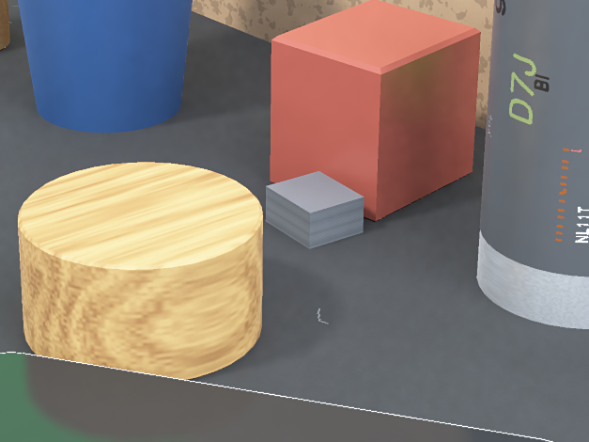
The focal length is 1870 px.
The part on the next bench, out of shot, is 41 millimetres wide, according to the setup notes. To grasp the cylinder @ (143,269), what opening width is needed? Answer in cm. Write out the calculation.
Distance ≈ 45.9 cm
Opposite edges: (21, 271), (261, 271)
Apparent size = 261 - 21 = 240 px
Real size = distance × apparent size / focal length = 45.9 × 240 / 1870 = 5.9 cm
